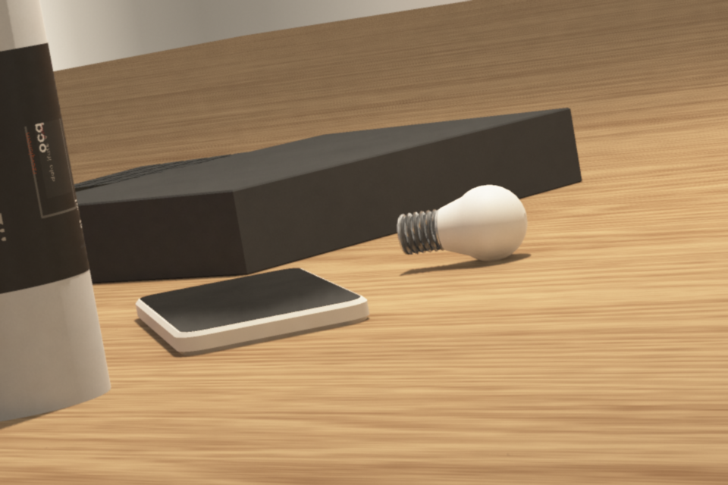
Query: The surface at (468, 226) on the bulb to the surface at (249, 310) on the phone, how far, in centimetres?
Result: 11.7
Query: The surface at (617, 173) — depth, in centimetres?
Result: 128.2
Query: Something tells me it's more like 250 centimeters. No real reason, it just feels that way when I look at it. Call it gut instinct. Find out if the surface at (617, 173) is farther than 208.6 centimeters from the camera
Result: No
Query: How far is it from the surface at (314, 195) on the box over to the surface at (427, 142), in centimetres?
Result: 7.9
